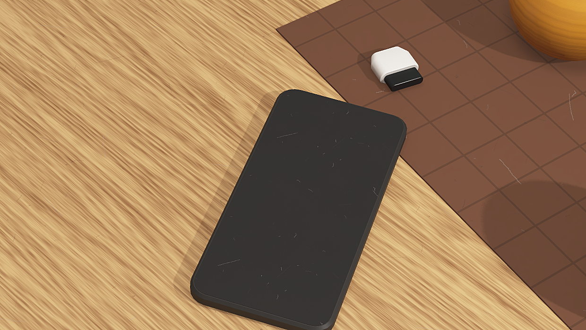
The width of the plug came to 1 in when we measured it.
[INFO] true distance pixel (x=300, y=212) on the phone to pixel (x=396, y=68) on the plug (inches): 4.9
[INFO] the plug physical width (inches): 1
